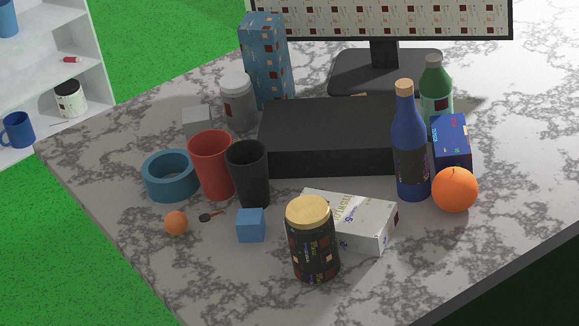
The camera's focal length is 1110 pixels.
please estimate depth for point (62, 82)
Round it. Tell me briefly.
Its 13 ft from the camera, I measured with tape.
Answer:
13 ft, as you mentioned.
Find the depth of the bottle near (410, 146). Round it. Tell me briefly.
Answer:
It's 7 ft away.
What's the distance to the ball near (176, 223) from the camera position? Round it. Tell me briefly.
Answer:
Depth: 7 ft.
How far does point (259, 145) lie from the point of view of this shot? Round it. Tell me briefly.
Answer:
It's 7 ft away.
